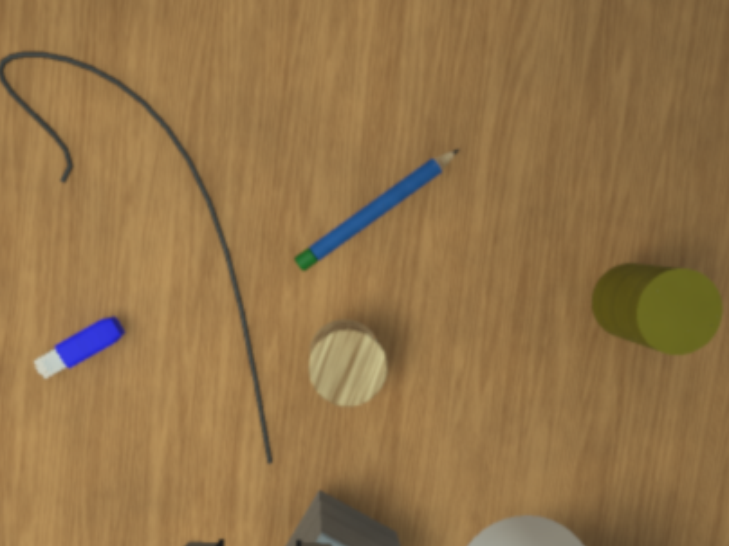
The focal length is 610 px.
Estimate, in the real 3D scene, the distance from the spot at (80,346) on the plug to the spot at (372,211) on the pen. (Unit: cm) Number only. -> 17.8
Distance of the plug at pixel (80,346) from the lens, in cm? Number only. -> 32.8
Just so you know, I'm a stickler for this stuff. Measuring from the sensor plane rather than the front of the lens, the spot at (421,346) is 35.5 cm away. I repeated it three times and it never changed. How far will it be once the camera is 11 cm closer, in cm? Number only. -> 24.5
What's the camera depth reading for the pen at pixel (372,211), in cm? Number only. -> 33.7
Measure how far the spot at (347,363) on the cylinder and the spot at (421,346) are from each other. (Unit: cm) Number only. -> 5.8
